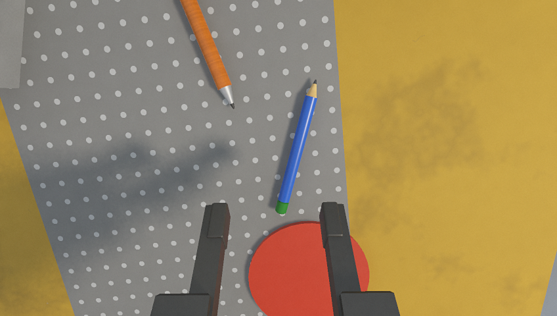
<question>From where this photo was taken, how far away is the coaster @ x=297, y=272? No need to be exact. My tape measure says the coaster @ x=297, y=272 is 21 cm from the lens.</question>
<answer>21 cm</answer>
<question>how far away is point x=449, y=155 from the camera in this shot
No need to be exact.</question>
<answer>~19 cm</answer>
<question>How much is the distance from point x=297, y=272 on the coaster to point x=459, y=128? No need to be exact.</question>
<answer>~15 cm</answer>
